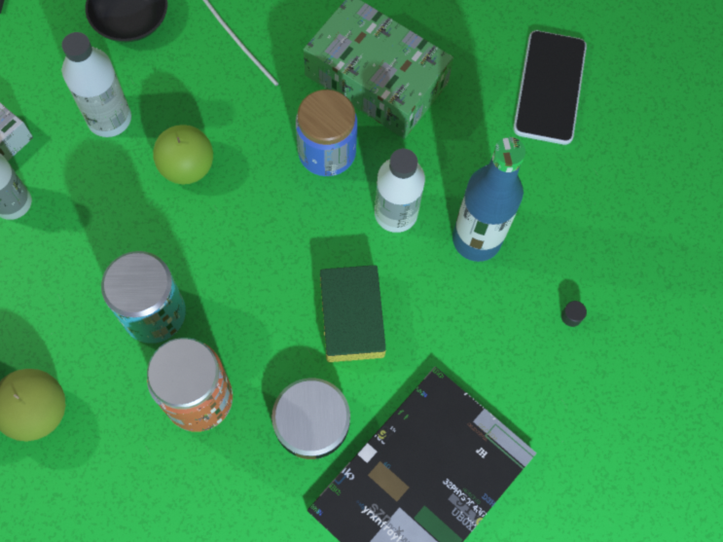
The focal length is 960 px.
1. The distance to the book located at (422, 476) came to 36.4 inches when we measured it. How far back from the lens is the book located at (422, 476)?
No need to estimate: it's 36.4 inches.
